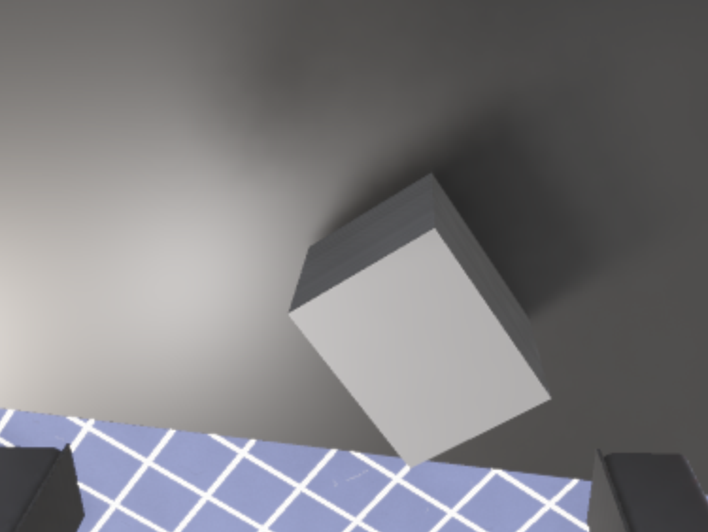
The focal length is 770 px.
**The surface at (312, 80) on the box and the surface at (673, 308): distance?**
roughly 10.6 cm

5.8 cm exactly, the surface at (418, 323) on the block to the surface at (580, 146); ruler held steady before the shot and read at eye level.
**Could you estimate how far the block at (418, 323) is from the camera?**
roughly 15.9 cm

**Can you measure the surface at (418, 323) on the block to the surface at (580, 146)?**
5.8 cm

